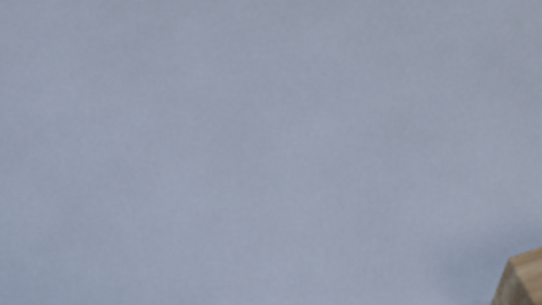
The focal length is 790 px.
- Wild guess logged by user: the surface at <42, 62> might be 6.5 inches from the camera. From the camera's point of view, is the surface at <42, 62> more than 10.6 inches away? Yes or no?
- yes
